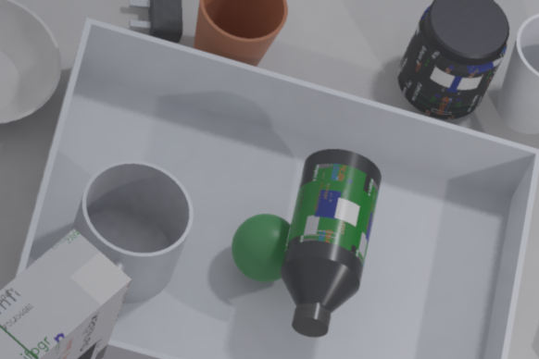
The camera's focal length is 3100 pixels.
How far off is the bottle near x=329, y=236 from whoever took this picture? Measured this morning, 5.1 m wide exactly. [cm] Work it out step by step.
5.1 m can't be right, so I'll go by the picture.
Real size: about 6.4 cm
Edges: (288, 235), (366, 251)
Size in pixels = sqrt((366 - 288)^2 + (251 - 235)^2) = 80 px
Depth = focal length * real size / size in pixels = 3100 * 6.4 / 80 = 248.0 cm
